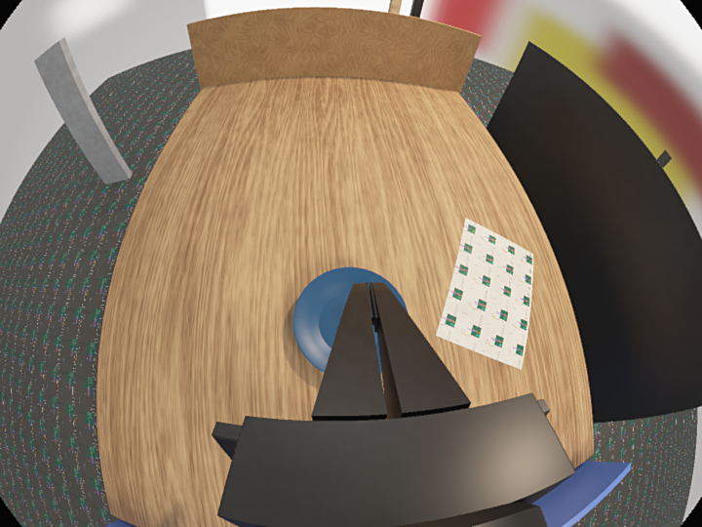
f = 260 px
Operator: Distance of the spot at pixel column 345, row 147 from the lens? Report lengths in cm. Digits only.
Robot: 64.2
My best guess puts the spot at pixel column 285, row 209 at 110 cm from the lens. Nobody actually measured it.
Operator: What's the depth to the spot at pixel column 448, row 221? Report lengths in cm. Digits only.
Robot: 56.4
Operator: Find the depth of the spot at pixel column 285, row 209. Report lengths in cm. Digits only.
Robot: 53.3
